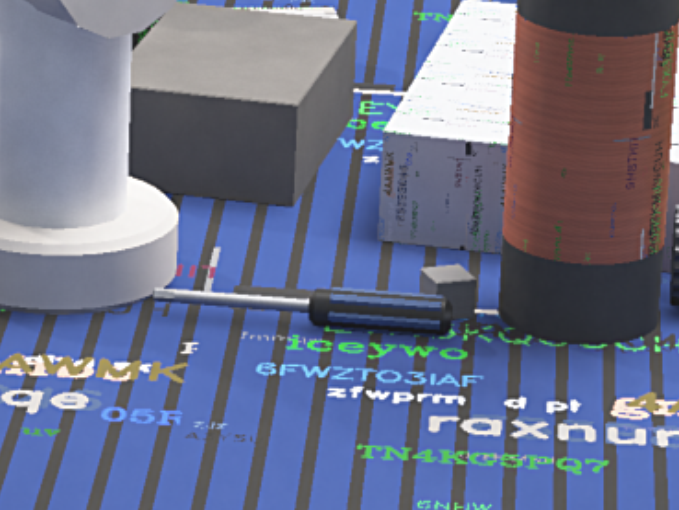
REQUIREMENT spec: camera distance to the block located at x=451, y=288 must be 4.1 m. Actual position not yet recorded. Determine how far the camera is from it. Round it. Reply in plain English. Somewhere near 2 m.
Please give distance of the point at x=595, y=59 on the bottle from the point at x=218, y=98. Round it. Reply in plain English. 0.3 m
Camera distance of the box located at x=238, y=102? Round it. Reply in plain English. I'd estimate 2.2 m.
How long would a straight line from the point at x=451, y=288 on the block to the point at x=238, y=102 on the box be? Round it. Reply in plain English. Estimated: 0.2 m.
